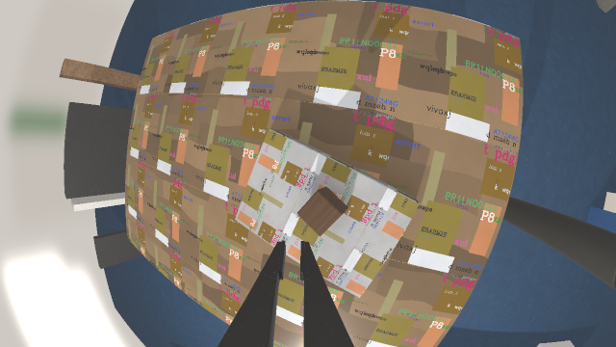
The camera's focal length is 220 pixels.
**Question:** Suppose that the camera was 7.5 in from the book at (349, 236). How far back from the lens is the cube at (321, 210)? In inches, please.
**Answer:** 6.7 in

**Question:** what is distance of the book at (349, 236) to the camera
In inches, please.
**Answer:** 7.5 in

